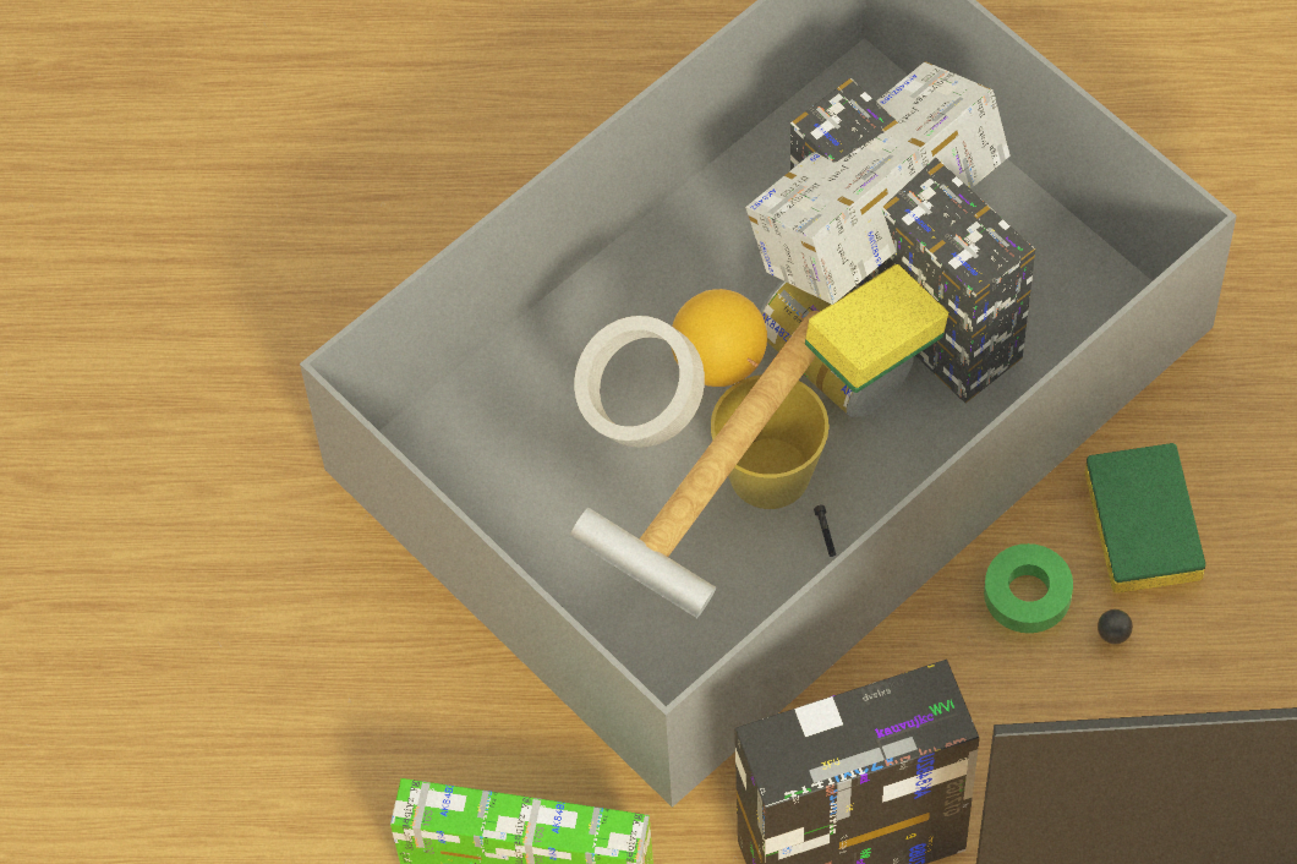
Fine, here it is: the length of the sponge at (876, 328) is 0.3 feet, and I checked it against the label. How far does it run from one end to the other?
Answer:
The answer is 0.3 feet.
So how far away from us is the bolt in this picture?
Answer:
8.4 feet from the camera.
